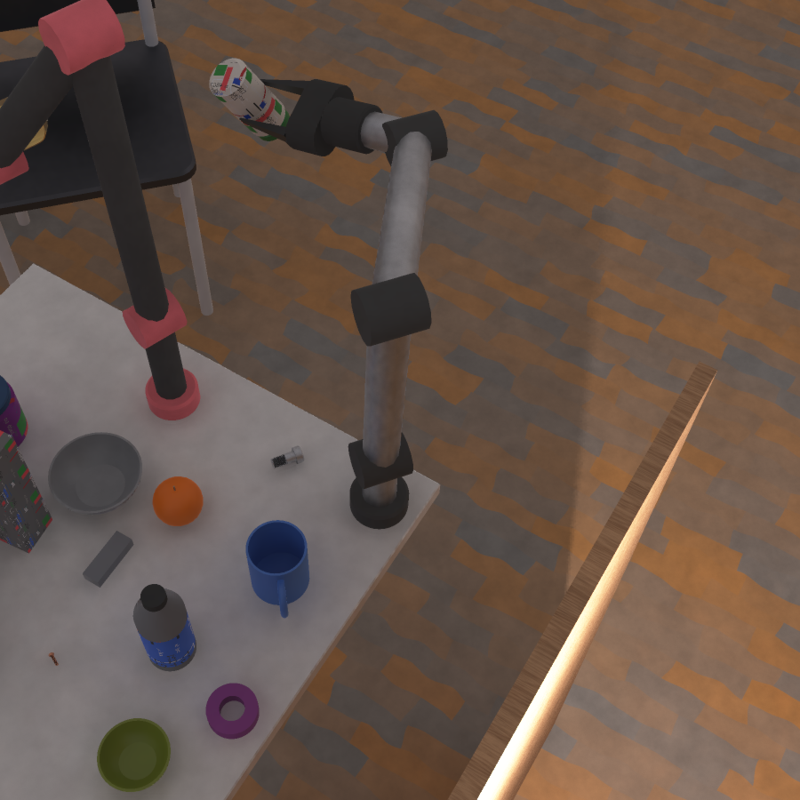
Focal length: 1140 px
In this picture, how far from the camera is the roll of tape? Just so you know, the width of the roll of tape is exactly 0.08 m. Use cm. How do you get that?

Real size = 8.0 cm (your figure)
Opposite edges: (207, 719), (257, 702)
Apparent size = √((257 - 207)² + (719 - 702)²) = 53 px
Depth = focal length × real size / apparent size = 1140 × 8.0 / 53 = 172.1 cm
